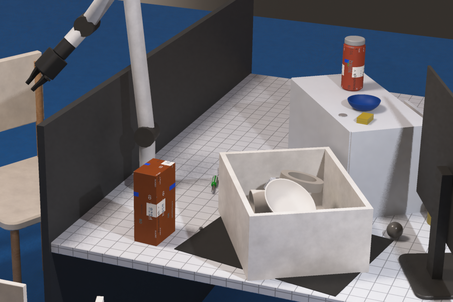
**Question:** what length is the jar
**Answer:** approximately 0.16 metres

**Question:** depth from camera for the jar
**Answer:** approximately 3.19 metres

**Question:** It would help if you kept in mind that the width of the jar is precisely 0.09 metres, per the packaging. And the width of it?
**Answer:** 0.09 metres

